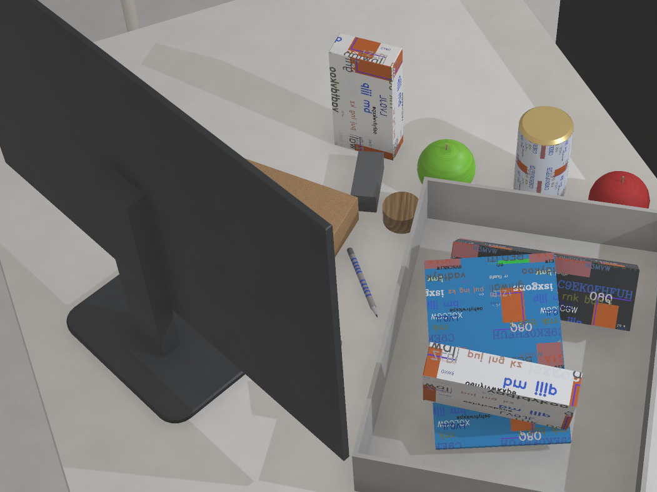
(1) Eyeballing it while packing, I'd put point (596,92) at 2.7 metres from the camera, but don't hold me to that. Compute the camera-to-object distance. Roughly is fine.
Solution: I'd say 2.3 metres.
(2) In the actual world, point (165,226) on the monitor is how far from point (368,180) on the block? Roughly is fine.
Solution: About 0.4 metres, straight-line.
